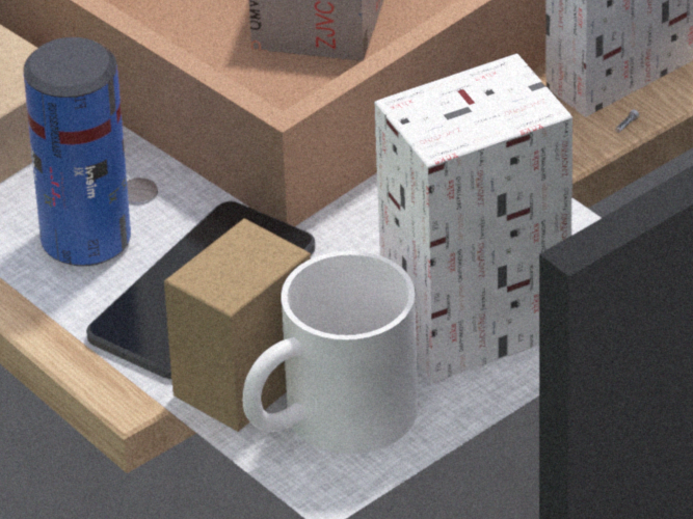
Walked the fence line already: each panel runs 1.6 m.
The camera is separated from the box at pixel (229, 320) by 2.3 m.
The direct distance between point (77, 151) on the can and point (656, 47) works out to 0.4 m.
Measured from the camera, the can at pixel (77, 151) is 2.4 m away.
